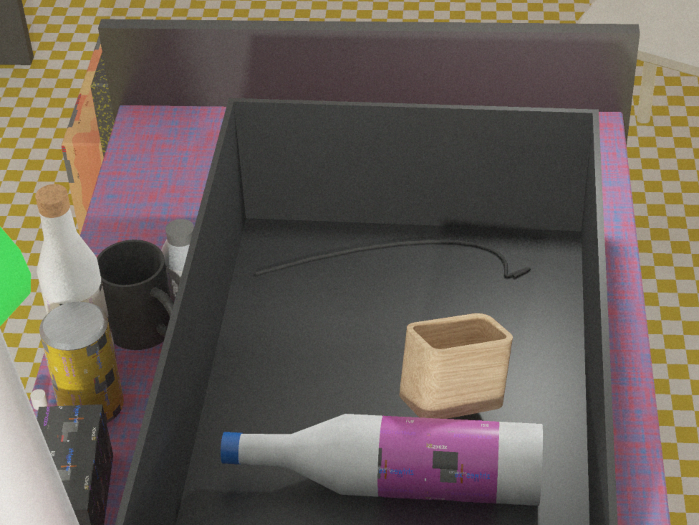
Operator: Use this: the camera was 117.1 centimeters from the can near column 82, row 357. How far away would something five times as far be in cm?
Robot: 585.5 centimeters
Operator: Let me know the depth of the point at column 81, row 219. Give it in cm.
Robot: 244.7 centimeters
